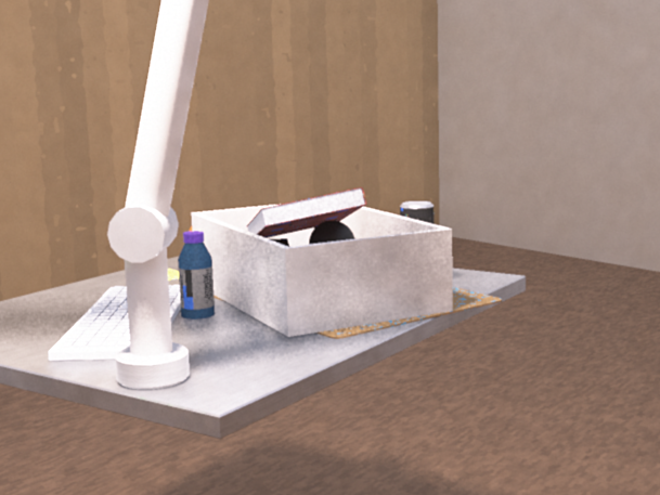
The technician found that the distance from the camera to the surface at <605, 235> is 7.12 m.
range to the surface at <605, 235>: 7.12 m.
